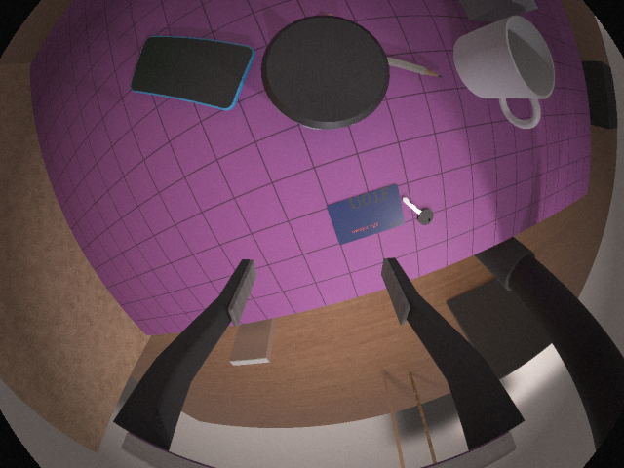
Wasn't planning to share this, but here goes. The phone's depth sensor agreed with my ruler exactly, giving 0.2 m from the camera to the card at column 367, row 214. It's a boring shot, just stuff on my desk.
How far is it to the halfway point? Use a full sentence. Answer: It works out to 0.1 m.
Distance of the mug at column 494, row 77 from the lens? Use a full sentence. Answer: The distance between the lens and the mug at column 494, row 77 is 0.1 m.
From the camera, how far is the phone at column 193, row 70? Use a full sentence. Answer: The distance from the camera to the phone at column 193, row 70 is 0.13 m.
